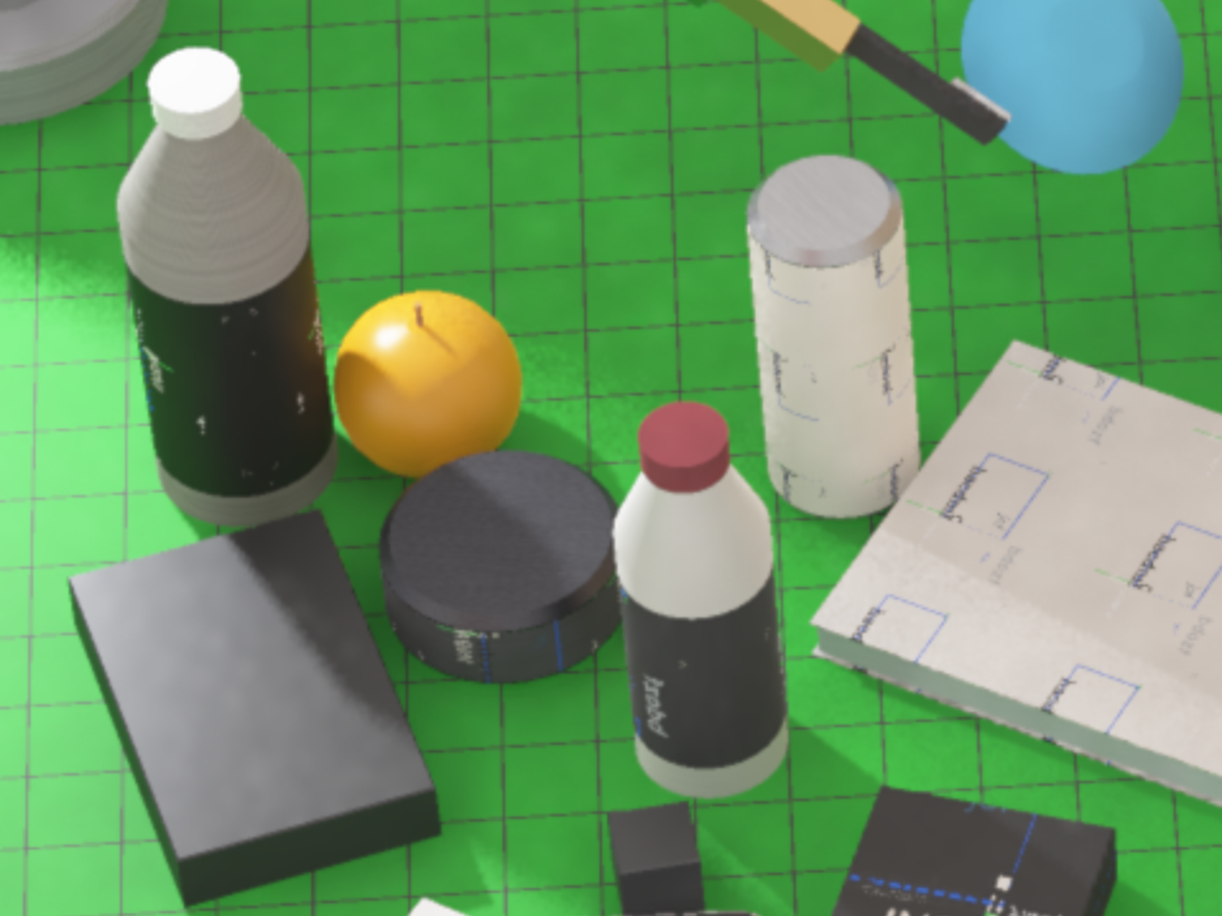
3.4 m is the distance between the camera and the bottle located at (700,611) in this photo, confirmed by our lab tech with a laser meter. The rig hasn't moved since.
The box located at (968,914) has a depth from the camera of 3.4 m.
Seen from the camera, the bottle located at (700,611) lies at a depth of 3.4 m.
